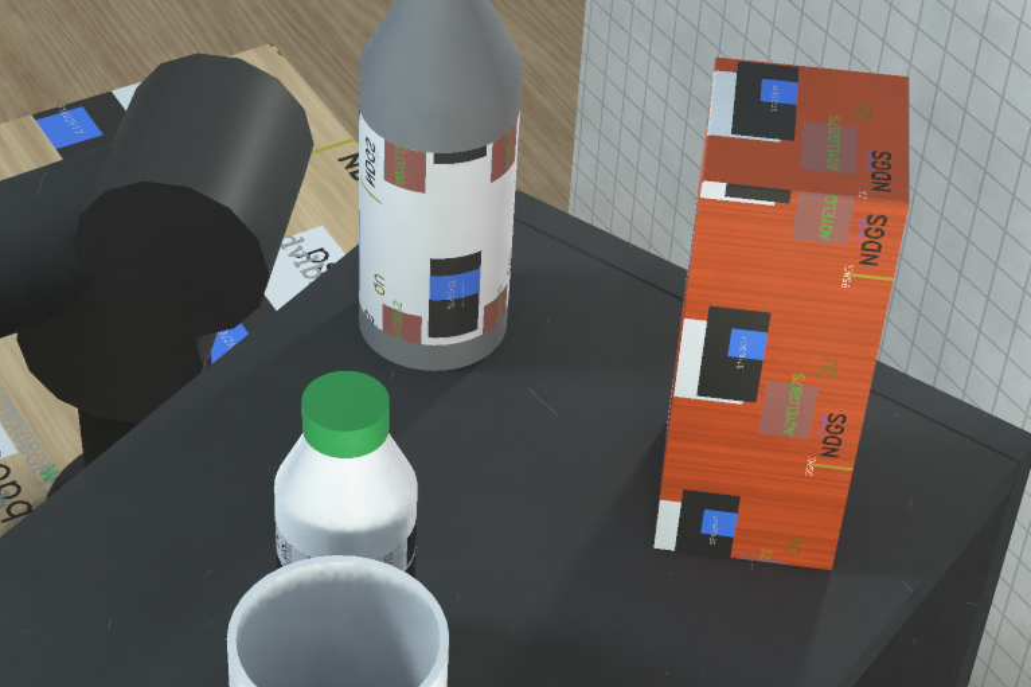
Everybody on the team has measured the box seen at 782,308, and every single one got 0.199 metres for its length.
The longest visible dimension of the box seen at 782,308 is 0.199 metres.
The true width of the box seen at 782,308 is 0.071 metres.
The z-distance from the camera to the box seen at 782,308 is 0.837 metres.
